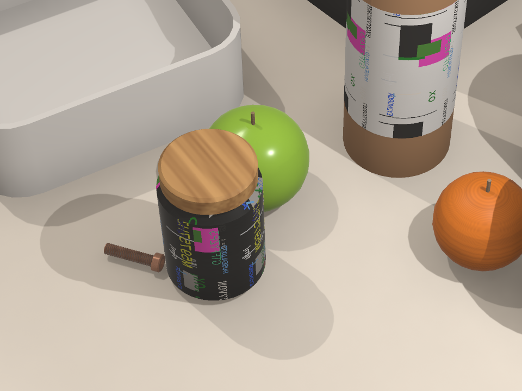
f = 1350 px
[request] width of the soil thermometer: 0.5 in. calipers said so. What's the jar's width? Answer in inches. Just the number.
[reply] 2.5
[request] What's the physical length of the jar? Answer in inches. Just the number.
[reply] 4.4
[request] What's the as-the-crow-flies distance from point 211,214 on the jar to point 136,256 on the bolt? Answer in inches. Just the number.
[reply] 4
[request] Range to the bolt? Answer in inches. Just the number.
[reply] 34.8
